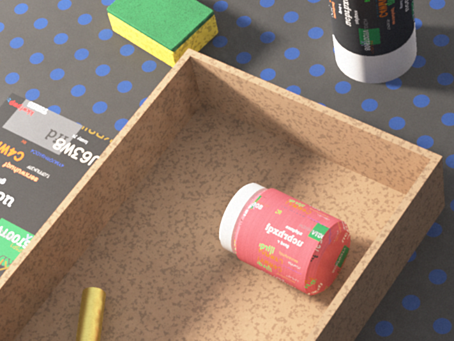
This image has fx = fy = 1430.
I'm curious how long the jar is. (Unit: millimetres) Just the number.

108

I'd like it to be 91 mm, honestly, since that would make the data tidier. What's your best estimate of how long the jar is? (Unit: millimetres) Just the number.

108

